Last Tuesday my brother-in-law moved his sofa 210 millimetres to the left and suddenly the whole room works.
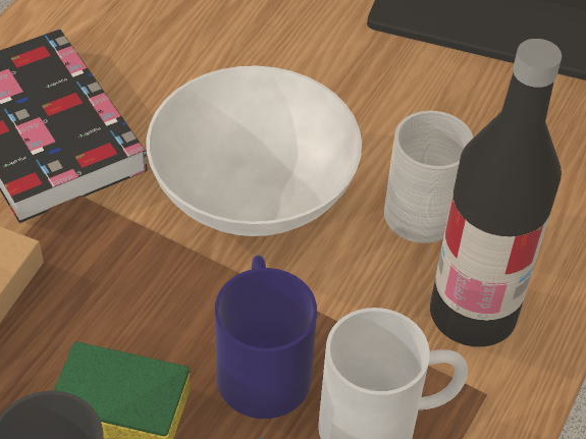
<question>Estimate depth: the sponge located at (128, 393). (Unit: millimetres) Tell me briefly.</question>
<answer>966 millimetres, roughly.</answer>
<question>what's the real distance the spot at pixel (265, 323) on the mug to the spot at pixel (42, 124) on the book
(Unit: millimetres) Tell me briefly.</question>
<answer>roughly 305 millimetres</answer>
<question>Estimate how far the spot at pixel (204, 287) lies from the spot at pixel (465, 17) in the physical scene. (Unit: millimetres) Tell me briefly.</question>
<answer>The distance is about 433 millimetres.</answer>
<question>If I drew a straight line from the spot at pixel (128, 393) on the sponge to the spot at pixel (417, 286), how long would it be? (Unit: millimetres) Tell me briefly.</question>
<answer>approx 277 millimetres</answer>
